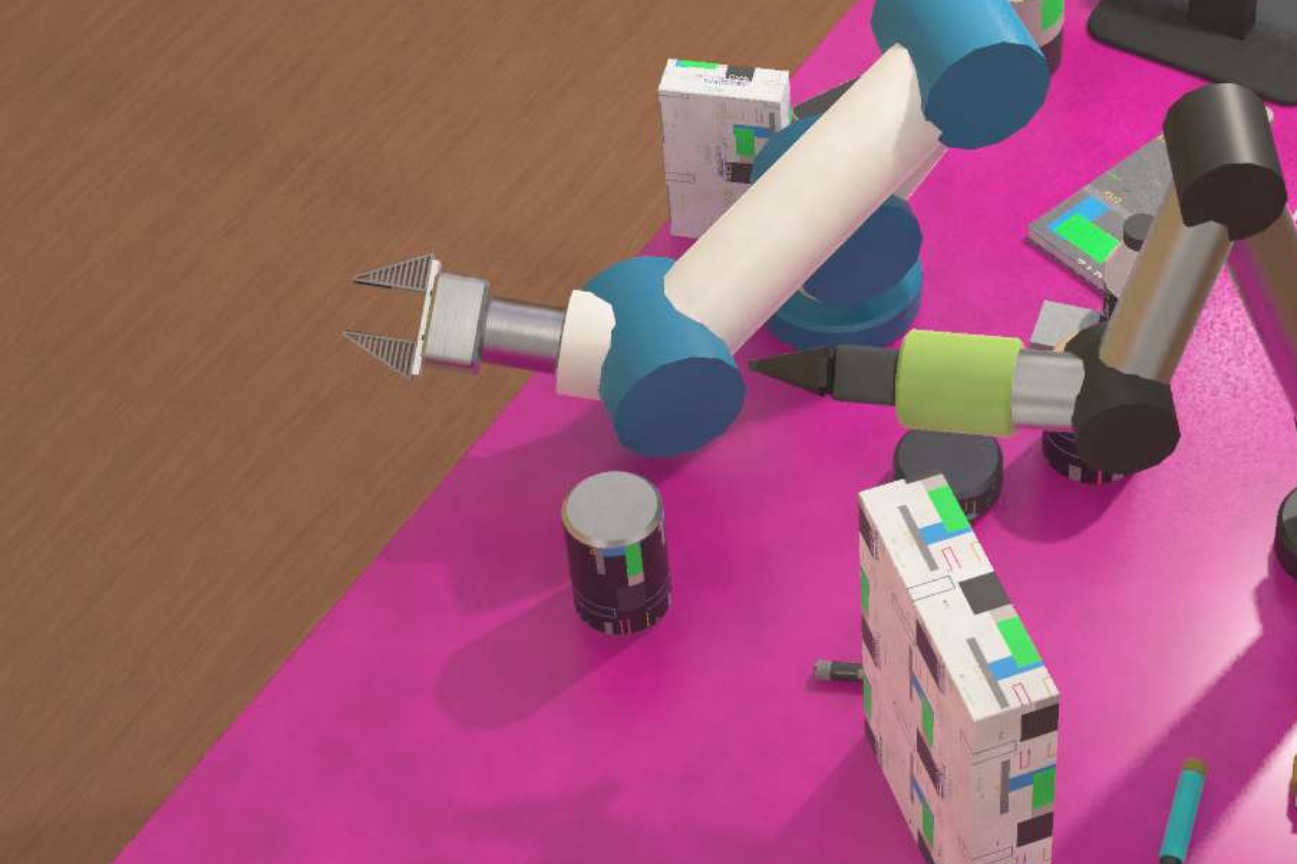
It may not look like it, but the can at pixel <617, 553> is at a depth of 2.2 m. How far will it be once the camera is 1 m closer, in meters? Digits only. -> 1.2
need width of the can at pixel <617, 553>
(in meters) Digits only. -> 0.07
